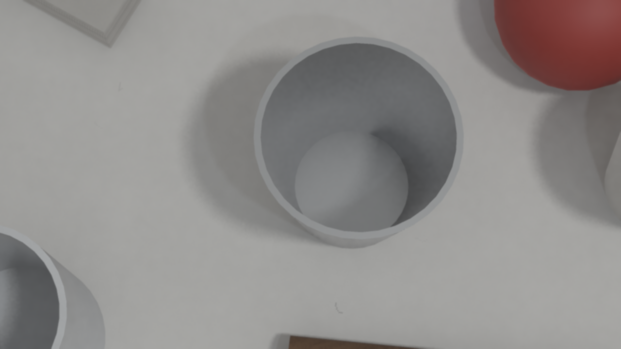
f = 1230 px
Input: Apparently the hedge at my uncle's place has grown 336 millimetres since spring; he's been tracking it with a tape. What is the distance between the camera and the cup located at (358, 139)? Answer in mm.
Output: 627
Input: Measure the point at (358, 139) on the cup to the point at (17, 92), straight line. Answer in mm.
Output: 178
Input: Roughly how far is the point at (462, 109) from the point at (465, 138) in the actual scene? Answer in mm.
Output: 16
